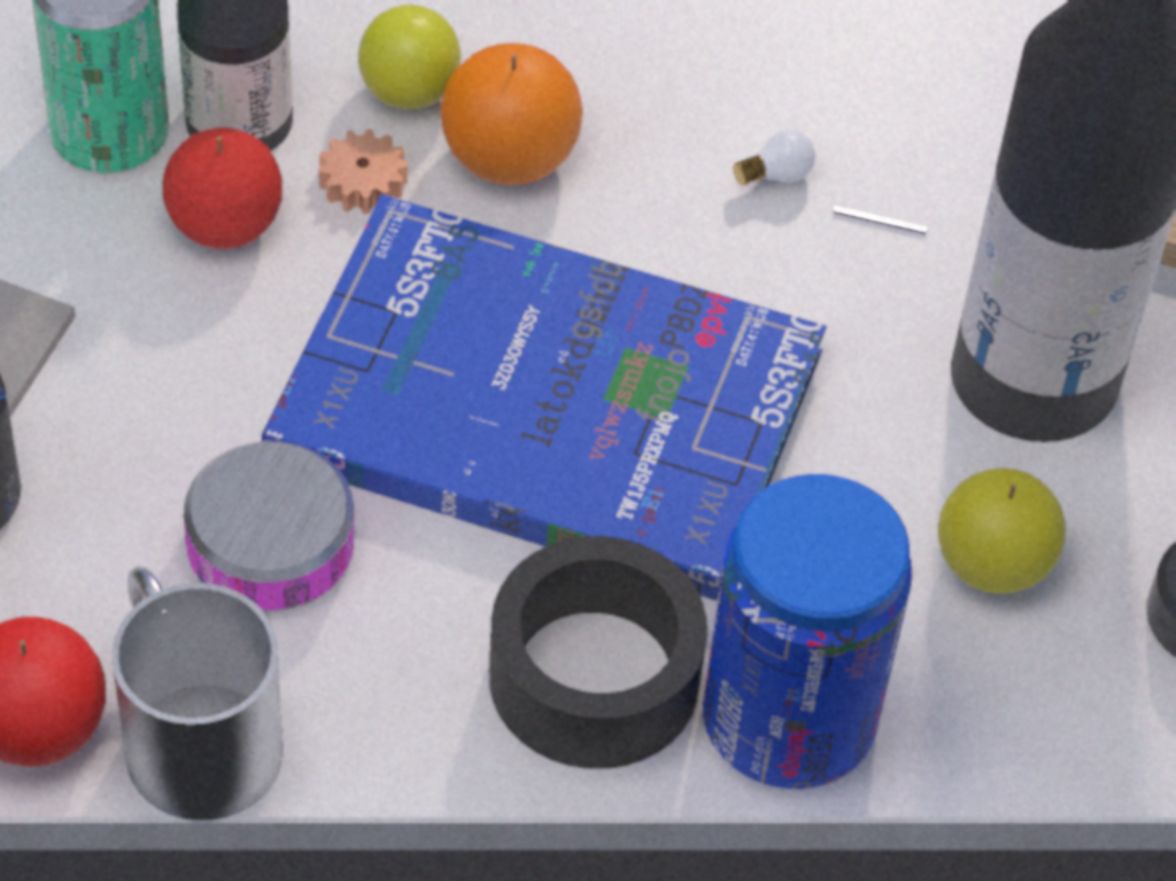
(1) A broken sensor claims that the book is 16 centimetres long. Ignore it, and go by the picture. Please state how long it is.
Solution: It measures roughly 25 centimetres.
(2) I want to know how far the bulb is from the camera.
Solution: 178 centimetres or so.
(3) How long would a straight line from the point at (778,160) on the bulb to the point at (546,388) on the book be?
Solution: About 20 centimetres.
